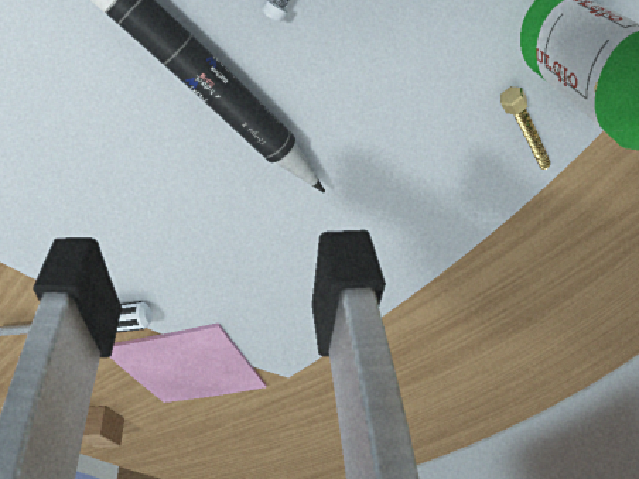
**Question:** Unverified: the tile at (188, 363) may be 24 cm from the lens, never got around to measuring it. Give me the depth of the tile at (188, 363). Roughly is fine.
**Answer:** 33 cm

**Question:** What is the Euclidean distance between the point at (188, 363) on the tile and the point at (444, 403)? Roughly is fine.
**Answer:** 30 cm

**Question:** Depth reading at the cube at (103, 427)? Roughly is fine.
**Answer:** 37 cm

